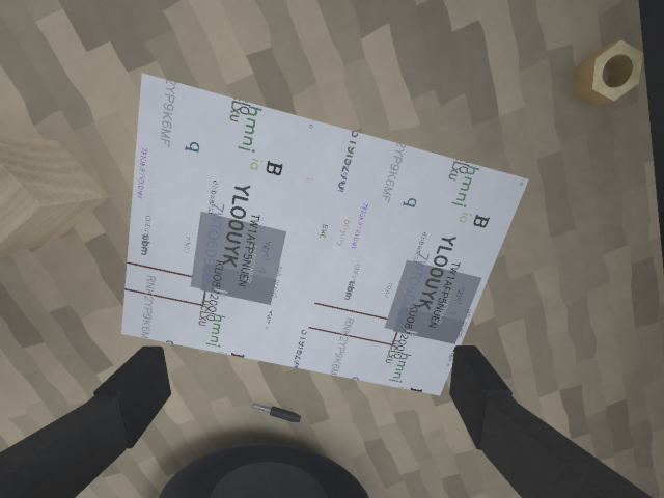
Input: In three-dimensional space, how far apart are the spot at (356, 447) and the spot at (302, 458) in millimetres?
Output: approximately 56 millimeters
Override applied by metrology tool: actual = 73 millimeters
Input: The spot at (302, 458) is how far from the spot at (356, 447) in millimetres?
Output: 73 millimeters
